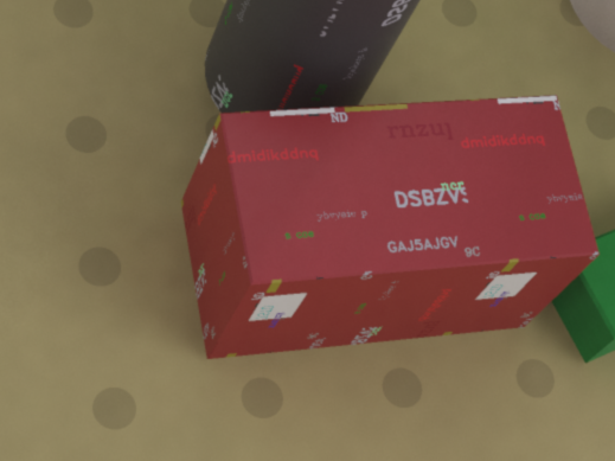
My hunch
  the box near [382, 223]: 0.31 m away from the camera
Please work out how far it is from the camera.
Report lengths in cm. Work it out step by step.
Actual size ≈ 14.9 cm
Edge pixels: (187, 238), (583, 198)
Size in the image = √((583 - 187)² + (238 - 198)²) = 398 px
Focal length ≈ 1700 px
Depth = focal length · actual size / size in the image = 1700 · 14.9 / 398 = 63.6 cm
